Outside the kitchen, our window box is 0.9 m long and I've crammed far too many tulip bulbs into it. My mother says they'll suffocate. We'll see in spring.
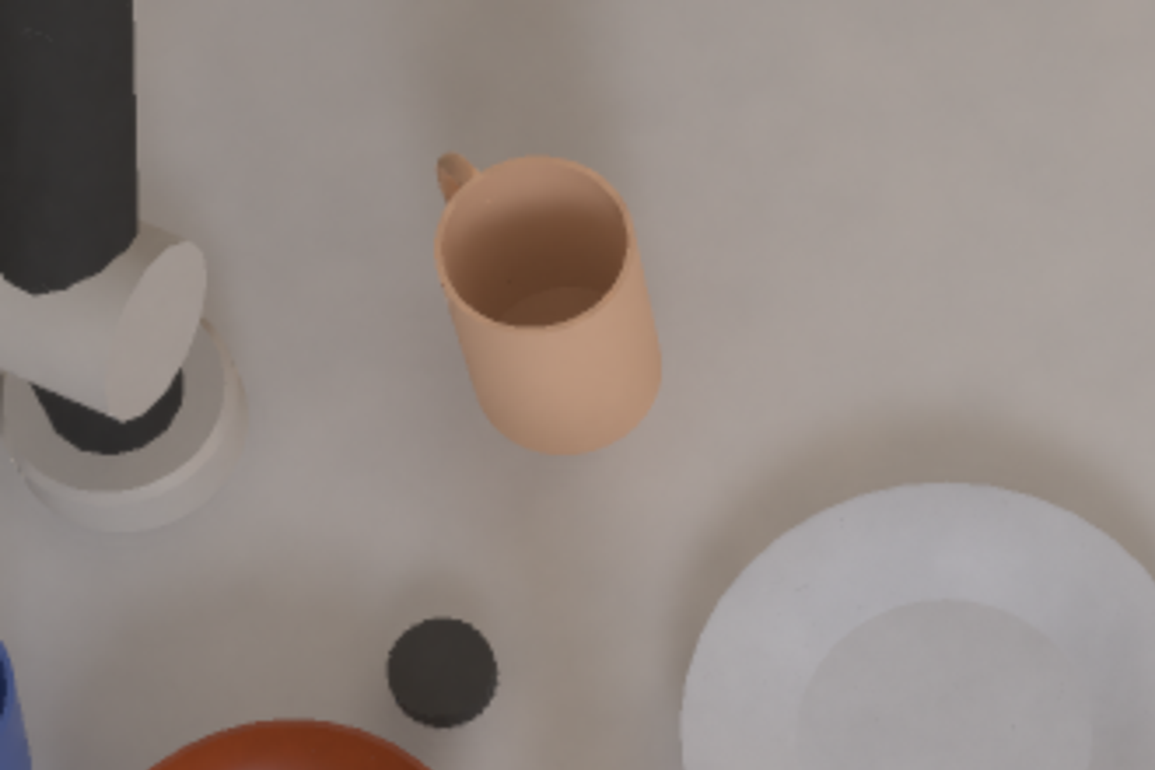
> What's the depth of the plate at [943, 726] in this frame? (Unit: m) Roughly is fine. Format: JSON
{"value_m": 1.7}
